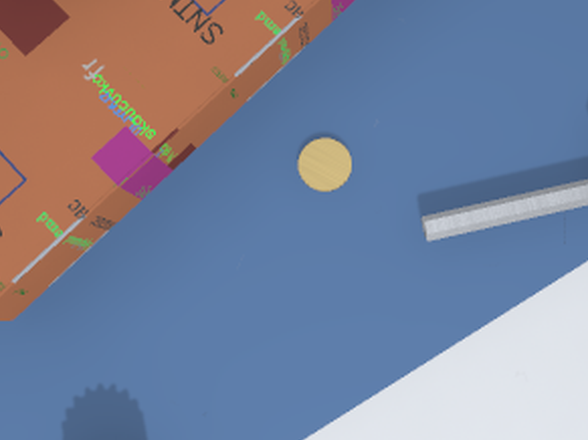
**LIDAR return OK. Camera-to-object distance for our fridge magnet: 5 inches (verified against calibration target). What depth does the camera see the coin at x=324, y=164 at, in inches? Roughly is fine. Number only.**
11

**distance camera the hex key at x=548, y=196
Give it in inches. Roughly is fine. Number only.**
11

